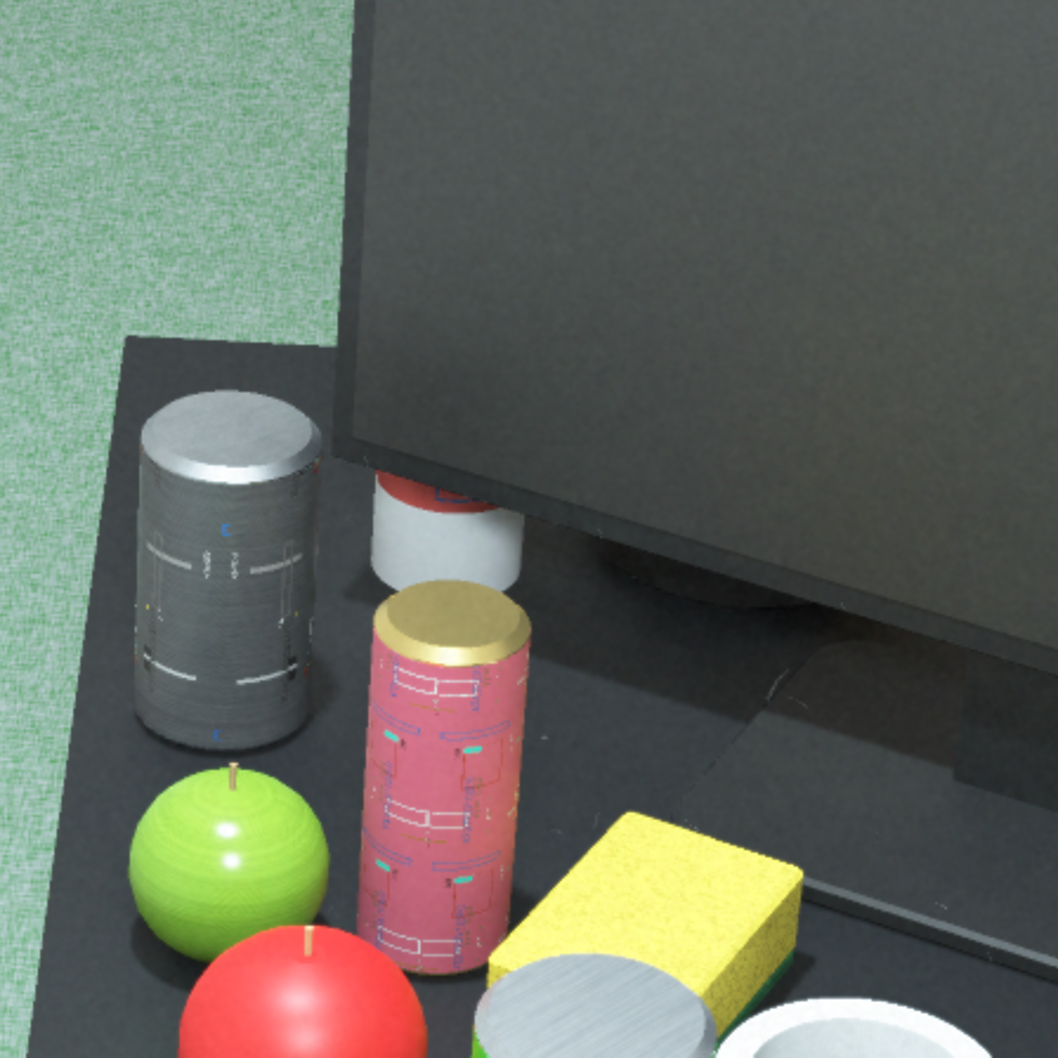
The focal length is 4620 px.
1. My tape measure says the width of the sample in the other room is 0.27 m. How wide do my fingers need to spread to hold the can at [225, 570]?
My estimate is 0.06 m.
